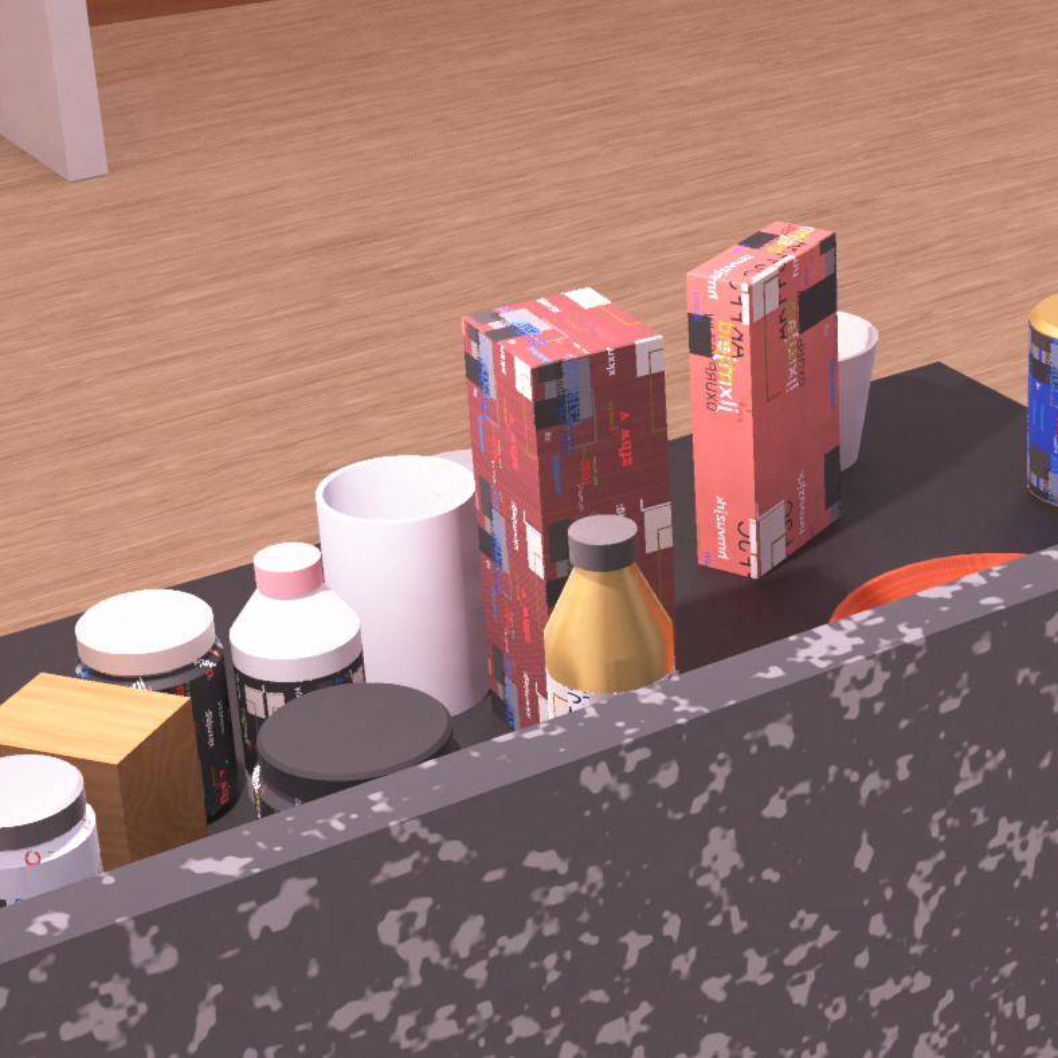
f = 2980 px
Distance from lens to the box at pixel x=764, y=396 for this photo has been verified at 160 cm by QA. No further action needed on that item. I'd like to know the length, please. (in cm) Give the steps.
Distance from the camera = 160.0 cm (your figure)
Edges: (760, 230), (767, 571)
Size in the image = √((767 - 760)² + (571 - 230)²) = 341 px
Physical size = distance from the camera · size in the image / focal length = 160.0 · 341 / 2980 = 18.3 cm
